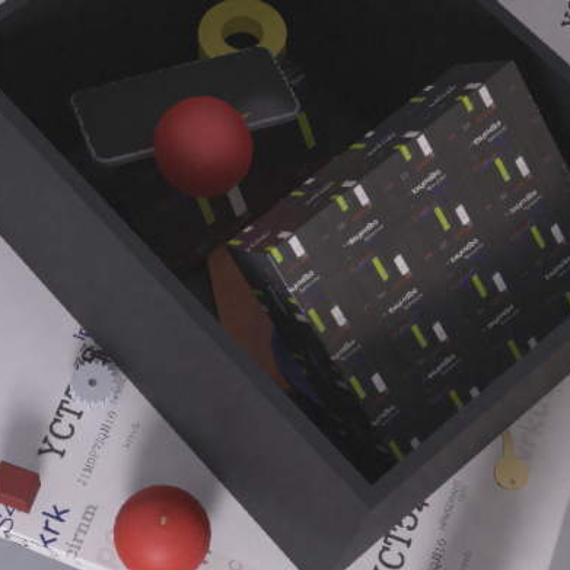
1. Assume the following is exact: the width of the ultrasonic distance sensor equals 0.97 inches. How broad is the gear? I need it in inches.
~1.3 inches.
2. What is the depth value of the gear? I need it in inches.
~39.6 inches.
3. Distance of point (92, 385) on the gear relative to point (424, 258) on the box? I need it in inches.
~11.3 inches.
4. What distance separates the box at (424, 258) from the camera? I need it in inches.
~32.8 inches.
